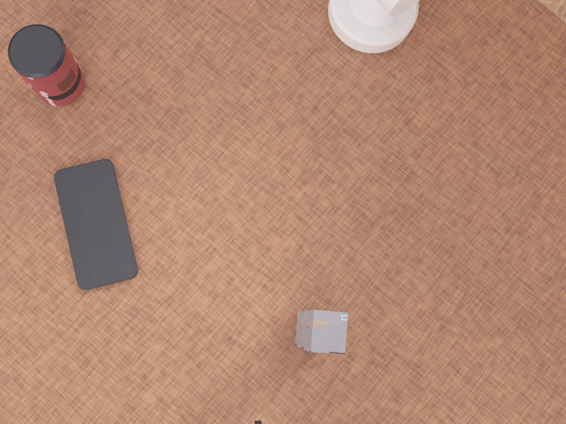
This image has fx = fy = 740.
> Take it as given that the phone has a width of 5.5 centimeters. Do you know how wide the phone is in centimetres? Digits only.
5.5
